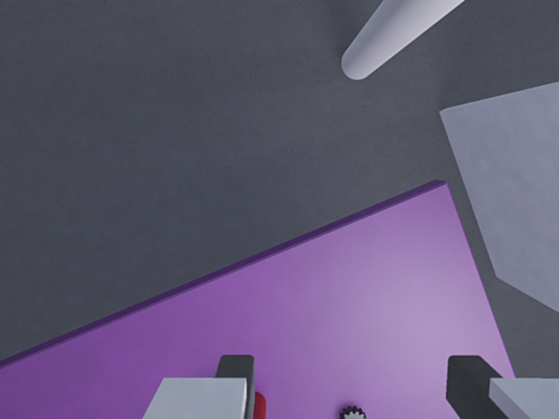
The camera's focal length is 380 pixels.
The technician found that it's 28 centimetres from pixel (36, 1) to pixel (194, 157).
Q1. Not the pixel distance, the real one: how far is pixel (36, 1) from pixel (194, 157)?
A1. It comes to 28 centimetres.

